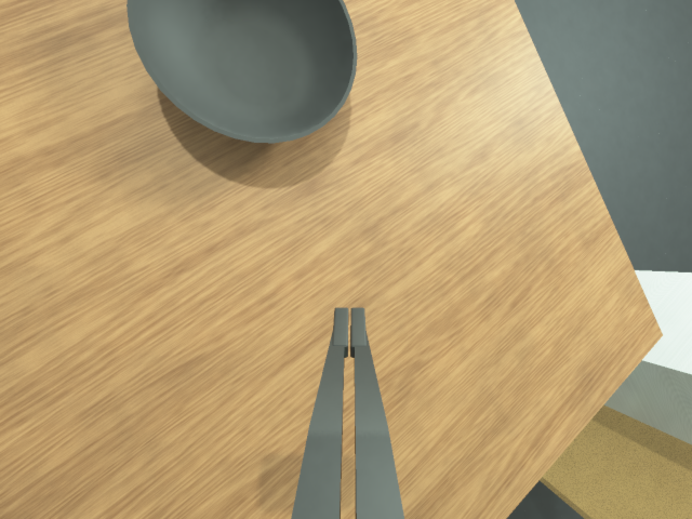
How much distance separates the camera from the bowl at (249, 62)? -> approx. 20.3 cm
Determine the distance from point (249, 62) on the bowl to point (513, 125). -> approx. 26.6 cm
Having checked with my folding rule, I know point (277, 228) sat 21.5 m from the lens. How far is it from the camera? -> I think there's been a mix-up: it looks like 21.5 cm, not 21.5 m.
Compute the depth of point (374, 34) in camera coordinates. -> approx. 23.5 cm
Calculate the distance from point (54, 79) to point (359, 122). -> approx. 21.7 cm
